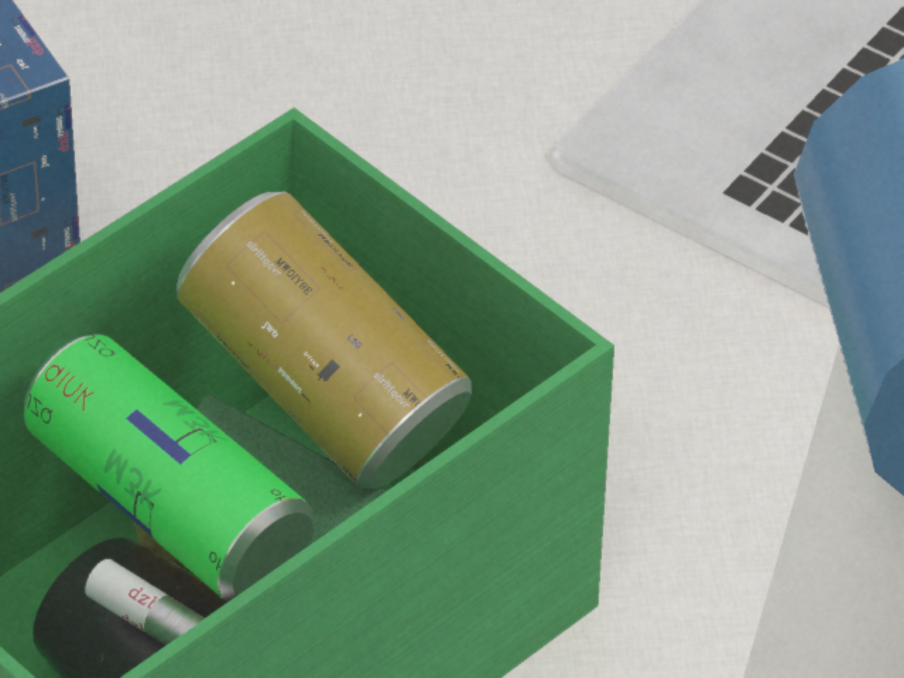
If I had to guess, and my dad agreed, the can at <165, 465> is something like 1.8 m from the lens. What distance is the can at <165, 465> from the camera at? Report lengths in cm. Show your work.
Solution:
Real span ≈ 13.7 cm
Opposite edges: (45, 360), (281, 564)
Span in the image = √((281 − 45)² + (564 − 360)²) = 312 px
Focal length ≈ 4320 px
Distance from the camera = focal length × real span ÷ span in the image = 4320 × 13.7 ÷ 312 = 189.7 cm
